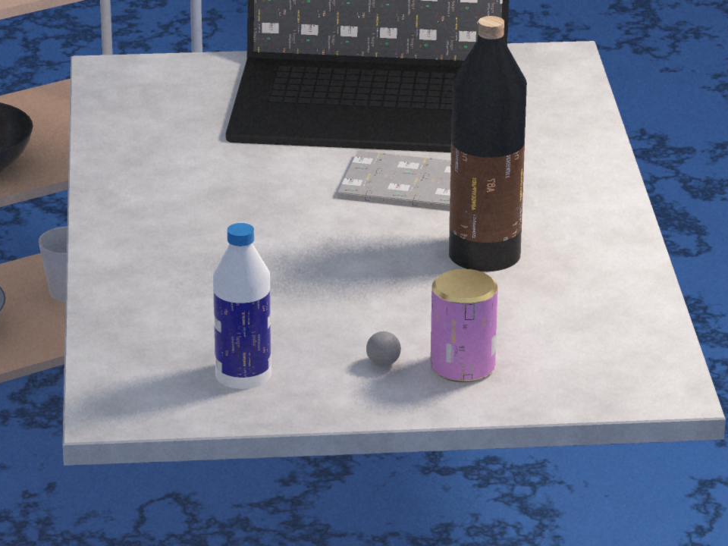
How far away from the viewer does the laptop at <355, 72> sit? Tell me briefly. Maybe 3.95 m.
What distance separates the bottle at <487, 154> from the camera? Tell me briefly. About 3.43 m from the camera.
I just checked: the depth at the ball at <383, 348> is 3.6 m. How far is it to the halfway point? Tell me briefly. That comes to 1.8 m.
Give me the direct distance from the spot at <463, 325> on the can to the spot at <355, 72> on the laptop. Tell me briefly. I get 0.87 m.
